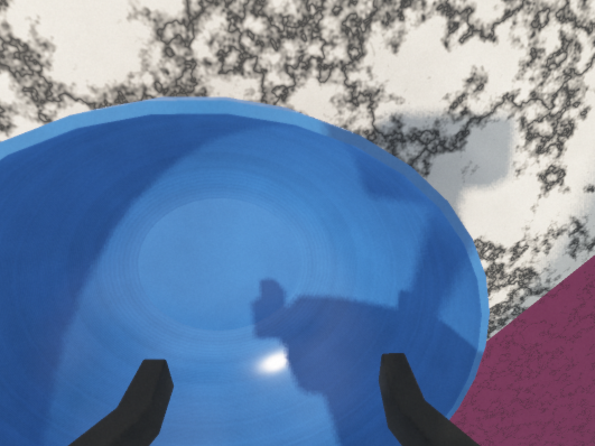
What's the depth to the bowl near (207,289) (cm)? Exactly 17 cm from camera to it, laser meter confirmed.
17
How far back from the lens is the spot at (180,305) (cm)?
17.2
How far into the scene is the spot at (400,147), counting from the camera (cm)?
15.7
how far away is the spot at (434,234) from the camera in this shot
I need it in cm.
11.8
